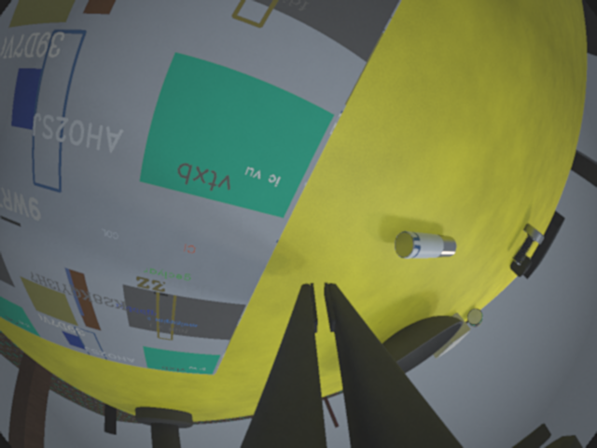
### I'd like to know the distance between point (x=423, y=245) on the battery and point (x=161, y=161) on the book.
0.119 m

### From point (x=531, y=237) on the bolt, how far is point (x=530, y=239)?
0.003 m

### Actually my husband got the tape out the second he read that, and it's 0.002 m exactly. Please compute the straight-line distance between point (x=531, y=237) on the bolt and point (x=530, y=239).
0.002 m

